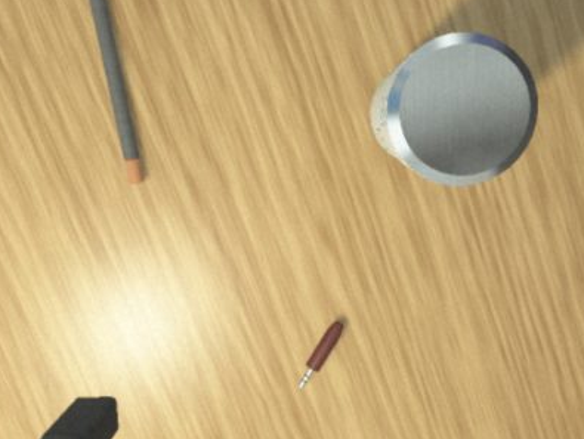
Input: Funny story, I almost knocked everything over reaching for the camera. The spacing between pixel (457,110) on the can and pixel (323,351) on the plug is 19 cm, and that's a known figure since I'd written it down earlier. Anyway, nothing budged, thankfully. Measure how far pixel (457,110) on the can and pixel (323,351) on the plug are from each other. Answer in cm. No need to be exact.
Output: 19
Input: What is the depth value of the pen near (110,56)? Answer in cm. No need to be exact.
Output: 37
